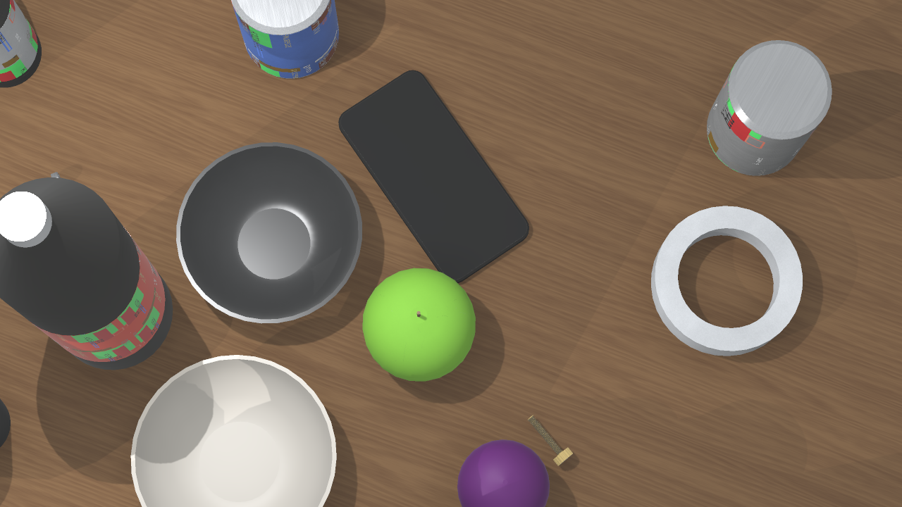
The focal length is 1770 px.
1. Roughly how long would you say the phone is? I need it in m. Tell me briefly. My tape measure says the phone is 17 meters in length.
I think there's been a mix-up: it looks like 0.16 meters, not 17 meters.
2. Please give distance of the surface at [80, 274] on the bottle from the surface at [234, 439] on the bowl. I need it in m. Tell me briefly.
Just about 0.268 meters.
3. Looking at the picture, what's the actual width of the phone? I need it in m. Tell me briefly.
0.077 meters or so.
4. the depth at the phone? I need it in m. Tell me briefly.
Looks like 1.346 meters.
